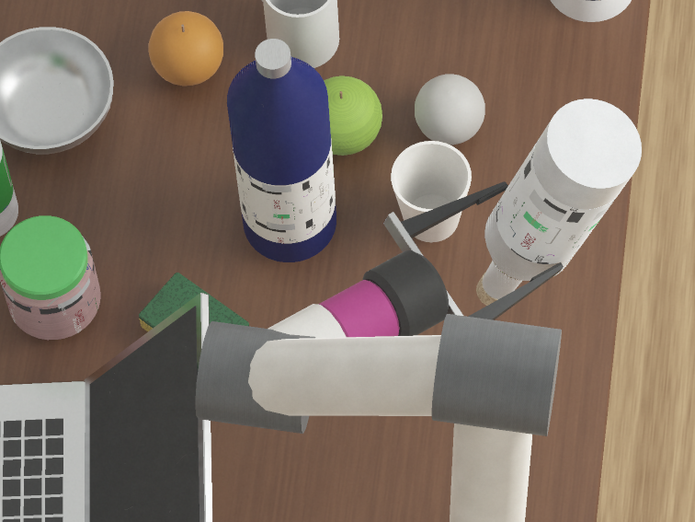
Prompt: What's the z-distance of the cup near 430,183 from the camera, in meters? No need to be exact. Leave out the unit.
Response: 2.8

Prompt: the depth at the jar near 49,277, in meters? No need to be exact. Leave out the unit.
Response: 2.7

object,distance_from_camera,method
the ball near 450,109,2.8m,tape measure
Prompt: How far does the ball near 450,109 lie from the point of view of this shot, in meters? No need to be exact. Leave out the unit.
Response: 2.8

